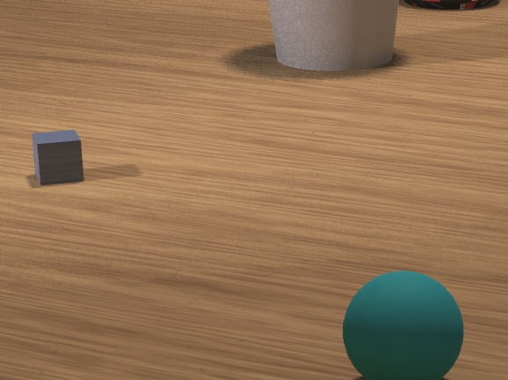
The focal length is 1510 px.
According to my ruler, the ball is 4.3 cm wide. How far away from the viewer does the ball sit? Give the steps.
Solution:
Physical size = 4.3 cm, as given
Opposite edges: (360, 289), (445, 373)
Size in pixels = √((445 - 360)² + (373 - 289)²) = 120 px
Distance = focal length · physical size / size in pixels = 1510 · 4.3 / 120 = 54.1 cm
